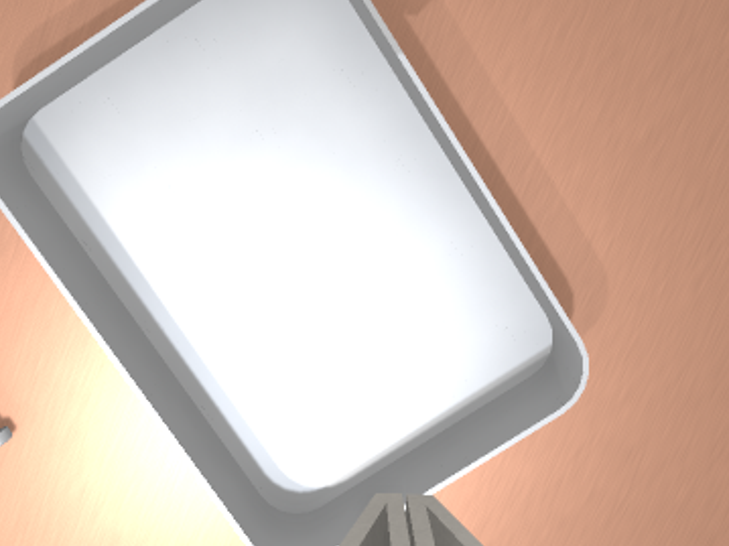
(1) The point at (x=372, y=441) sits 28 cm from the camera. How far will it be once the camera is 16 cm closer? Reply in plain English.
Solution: Going by the figure you gave, it's 12 cm.
